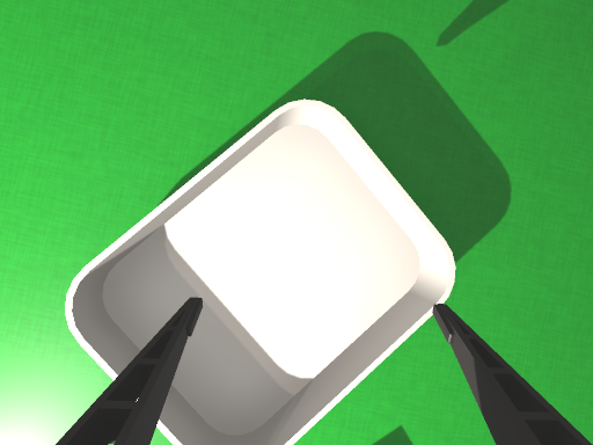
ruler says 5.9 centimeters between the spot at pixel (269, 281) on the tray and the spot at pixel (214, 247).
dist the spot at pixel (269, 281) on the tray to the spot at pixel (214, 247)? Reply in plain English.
Using the given value, 5.9 centimeters.

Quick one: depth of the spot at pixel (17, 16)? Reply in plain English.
It's 32.9 centimeters away.

